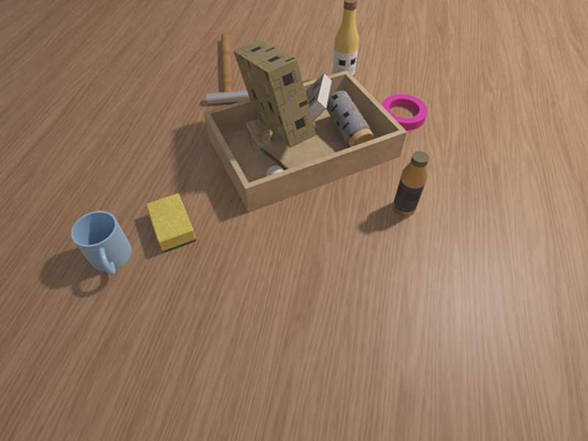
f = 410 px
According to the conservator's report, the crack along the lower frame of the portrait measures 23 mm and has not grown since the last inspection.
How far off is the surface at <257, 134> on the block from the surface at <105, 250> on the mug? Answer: 415 mm.
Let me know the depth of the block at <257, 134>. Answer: 952 mm.
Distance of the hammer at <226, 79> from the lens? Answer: 1113 mm.
